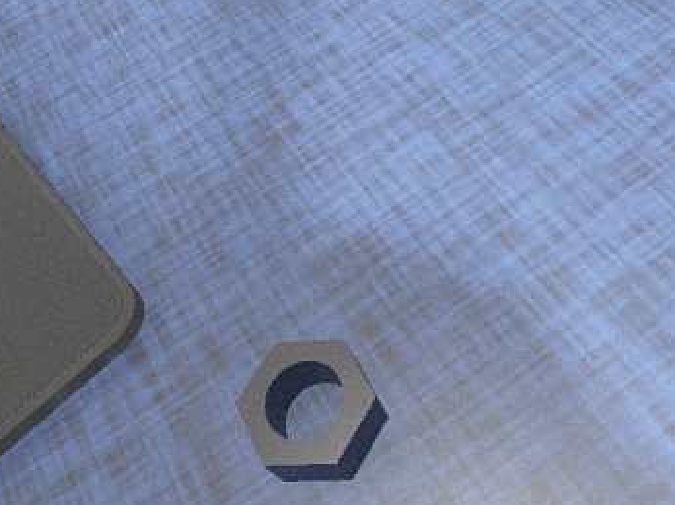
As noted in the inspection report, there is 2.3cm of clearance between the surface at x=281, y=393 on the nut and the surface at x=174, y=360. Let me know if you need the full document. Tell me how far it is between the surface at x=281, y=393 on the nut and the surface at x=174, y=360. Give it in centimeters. 2.3
